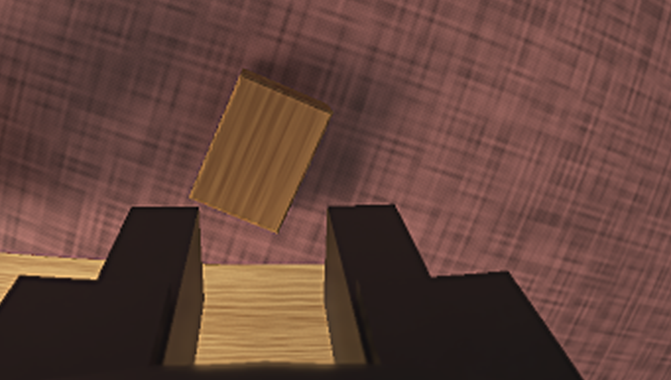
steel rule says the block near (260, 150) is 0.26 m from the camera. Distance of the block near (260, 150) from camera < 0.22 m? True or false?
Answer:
False
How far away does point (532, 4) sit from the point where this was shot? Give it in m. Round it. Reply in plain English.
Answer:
0.29 m from the camera.
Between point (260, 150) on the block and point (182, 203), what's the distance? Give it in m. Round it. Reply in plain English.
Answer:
It comes to 0.06 m.
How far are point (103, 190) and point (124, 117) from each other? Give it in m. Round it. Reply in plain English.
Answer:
Straight line: 0.04 m.
